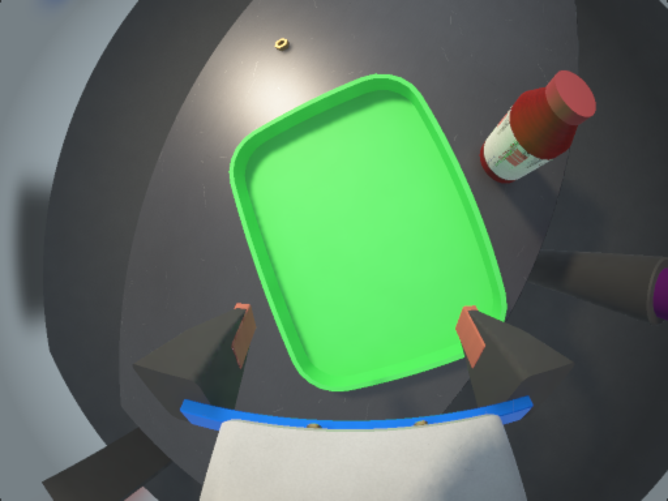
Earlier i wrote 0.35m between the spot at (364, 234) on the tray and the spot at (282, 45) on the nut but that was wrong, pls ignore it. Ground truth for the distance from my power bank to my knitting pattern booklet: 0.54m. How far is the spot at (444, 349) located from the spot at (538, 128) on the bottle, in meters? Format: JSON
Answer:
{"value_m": 0.203}
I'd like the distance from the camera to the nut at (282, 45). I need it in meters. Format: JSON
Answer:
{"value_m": 0.252}
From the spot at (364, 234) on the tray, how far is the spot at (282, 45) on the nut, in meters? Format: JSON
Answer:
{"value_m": 0.263}
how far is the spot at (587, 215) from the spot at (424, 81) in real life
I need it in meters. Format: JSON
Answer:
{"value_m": 1.164}
